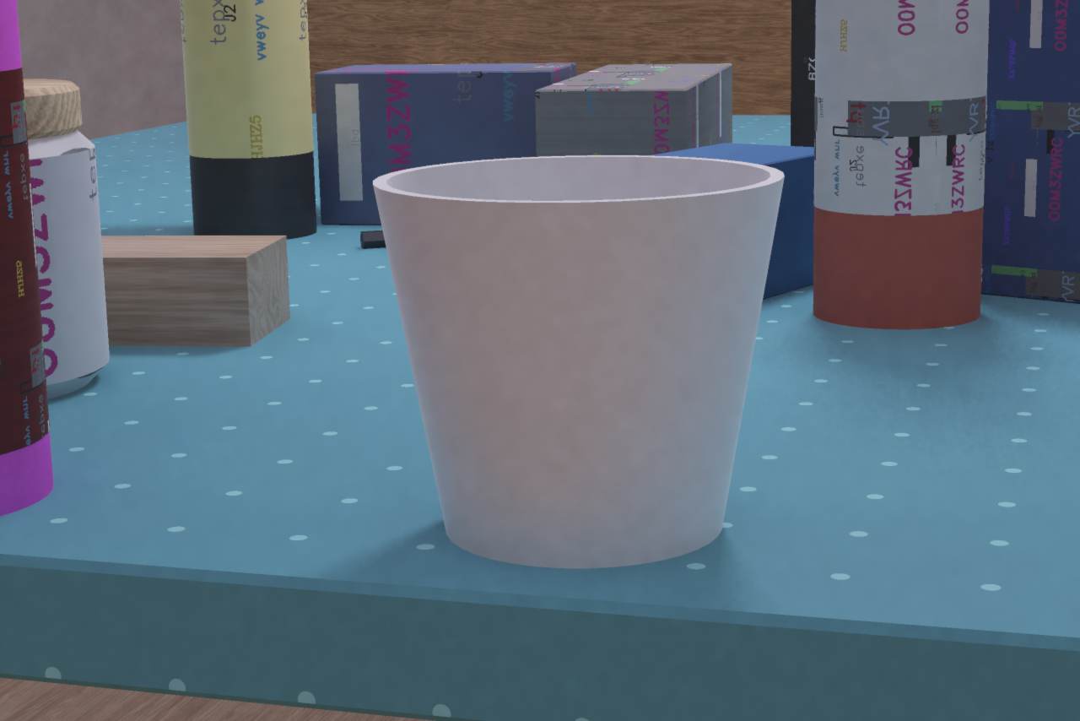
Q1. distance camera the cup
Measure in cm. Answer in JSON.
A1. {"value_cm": 39.1}

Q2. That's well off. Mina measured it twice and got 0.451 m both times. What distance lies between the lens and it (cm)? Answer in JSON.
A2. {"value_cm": 45.1}

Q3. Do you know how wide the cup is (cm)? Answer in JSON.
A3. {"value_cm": 8.7}

